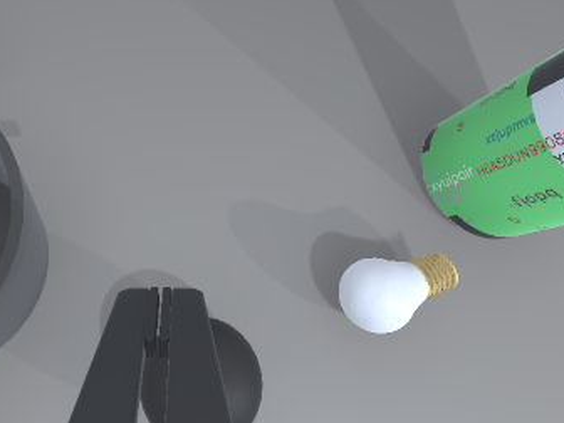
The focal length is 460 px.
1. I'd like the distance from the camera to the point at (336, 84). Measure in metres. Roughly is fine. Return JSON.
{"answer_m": 0.25}
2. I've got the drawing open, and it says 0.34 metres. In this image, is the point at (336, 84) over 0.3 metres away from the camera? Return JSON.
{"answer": true}
